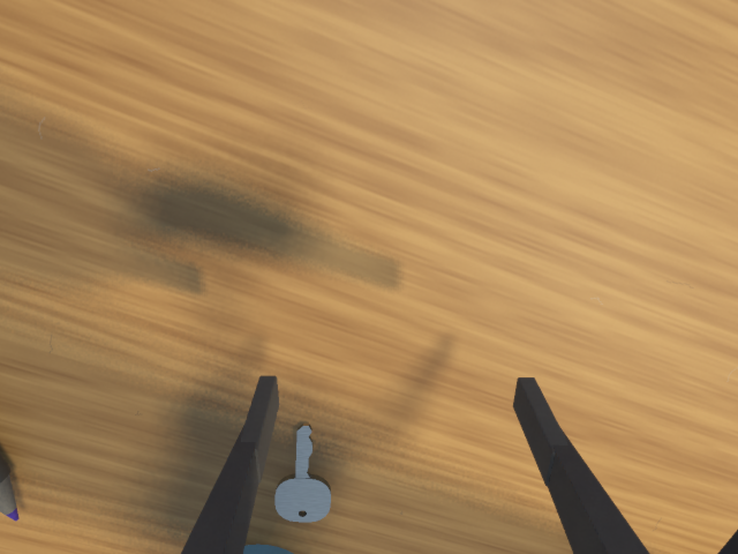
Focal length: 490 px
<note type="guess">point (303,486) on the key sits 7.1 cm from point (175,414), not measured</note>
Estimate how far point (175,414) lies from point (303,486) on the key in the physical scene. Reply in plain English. About 6.8 cm.
